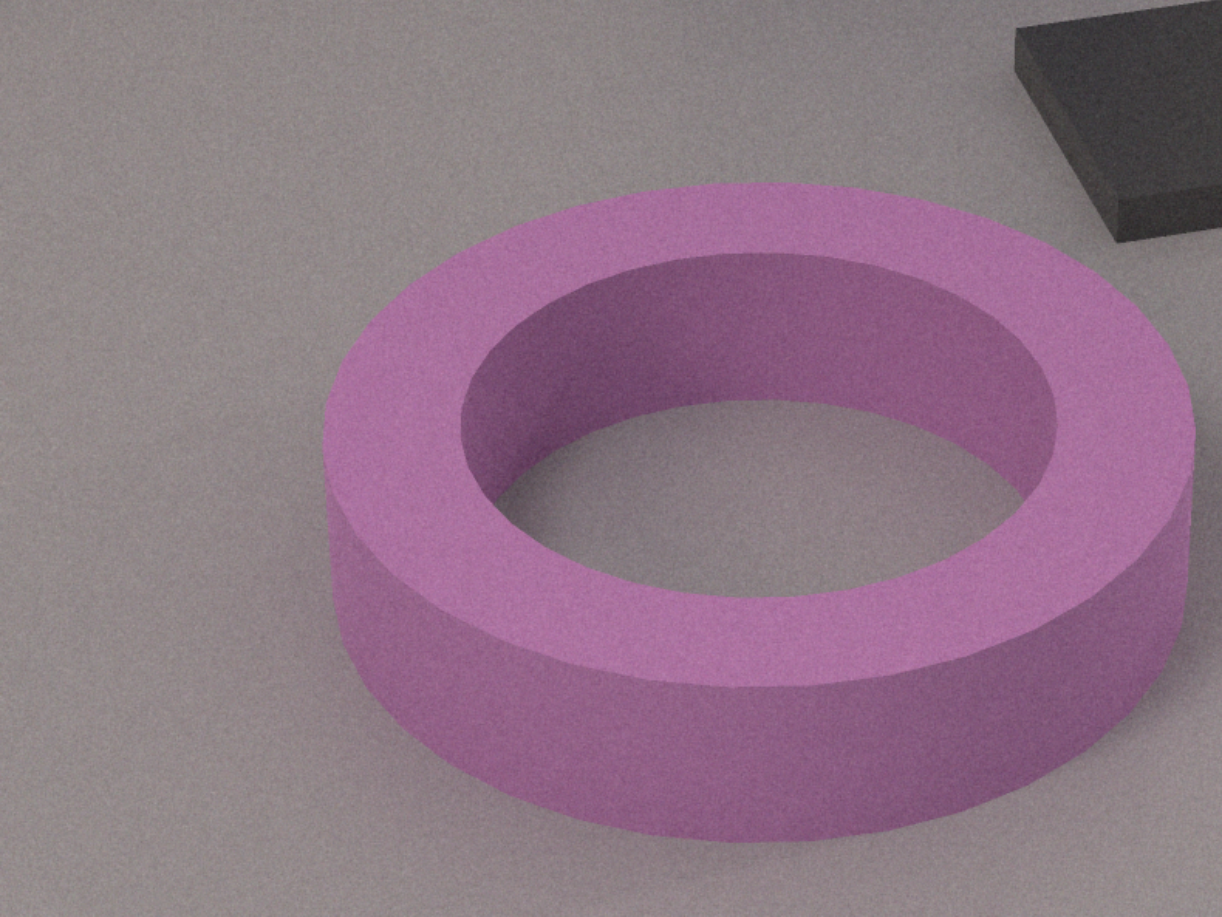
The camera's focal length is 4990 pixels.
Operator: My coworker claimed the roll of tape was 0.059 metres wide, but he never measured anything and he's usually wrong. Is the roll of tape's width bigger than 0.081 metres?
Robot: Yes
